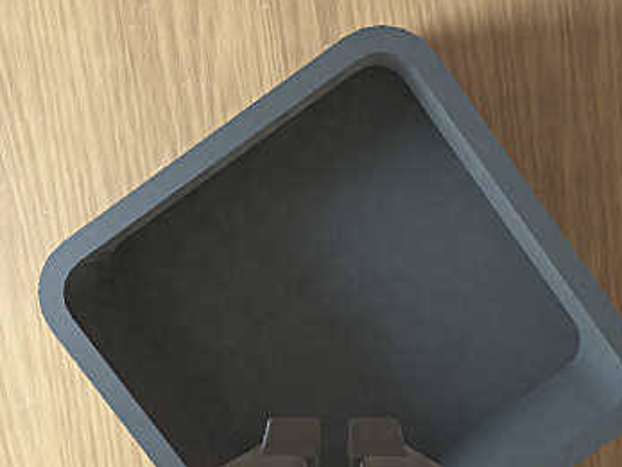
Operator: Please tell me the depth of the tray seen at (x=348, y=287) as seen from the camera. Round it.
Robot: 27 cm.
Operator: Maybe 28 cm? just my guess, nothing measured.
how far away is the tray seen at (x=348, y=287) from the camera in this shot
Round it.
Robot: 27 cm.
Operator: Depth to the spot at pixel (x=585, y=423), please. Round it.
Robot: 23 cm.
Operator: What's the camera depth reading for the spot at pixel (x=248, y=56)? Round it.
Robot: 27 cm.
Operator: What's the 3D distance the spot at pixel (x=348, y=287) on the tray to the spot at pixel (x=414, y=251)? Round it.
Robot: 3 cm.
